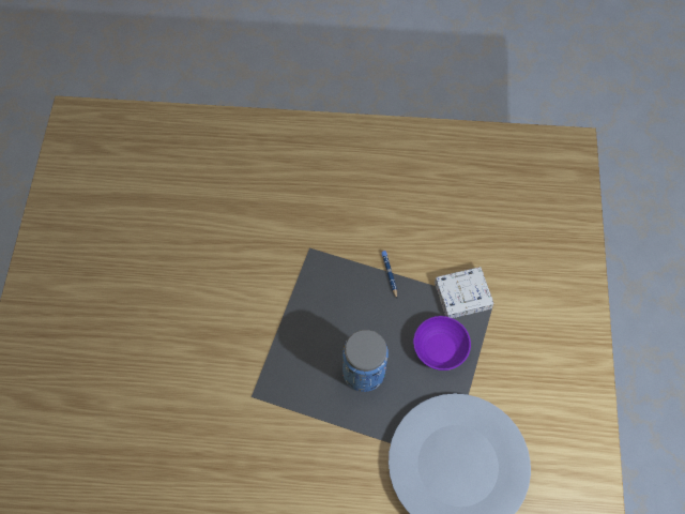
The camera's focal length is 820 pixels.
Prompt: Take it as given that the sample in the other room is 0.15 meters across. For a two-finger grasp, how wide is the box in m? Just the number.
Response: 0.09

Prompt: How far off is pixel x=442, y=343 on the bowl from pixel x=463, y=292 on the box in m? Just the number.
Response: 0.11

